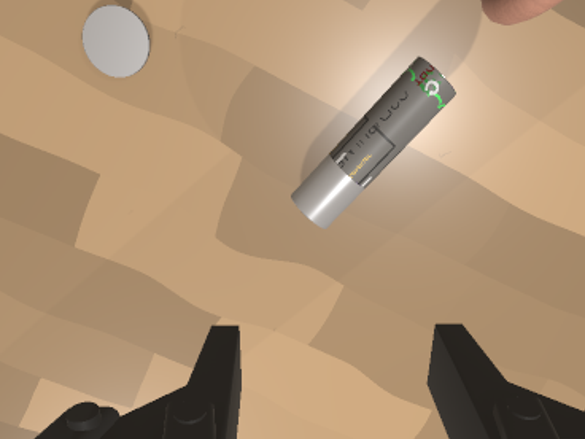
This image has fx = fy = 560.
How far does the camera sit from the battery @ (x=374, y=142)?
19.4 cm
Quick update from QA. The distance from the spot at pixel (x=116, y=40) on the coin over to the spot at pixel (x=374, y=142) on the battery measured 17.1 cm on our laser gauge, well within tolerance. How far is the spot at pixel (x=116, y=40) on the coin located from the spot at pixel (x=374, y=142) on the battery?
17.1 cm
